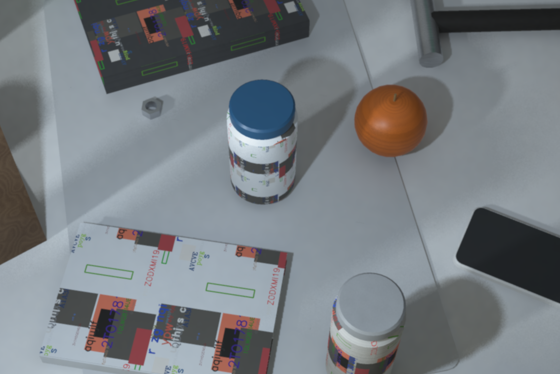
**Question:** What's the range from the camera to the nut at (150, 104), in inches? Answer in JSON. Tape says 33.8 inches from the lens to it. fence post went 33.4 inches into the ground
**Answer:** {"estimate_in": 33.8}

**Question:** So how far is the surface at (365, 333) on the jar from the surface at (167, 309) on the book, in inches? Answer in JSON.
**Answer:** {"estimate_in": 7.3}

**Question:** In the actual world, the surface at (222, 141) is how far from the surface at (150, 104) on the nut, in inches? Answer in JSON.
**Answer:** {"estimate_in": 2.9}

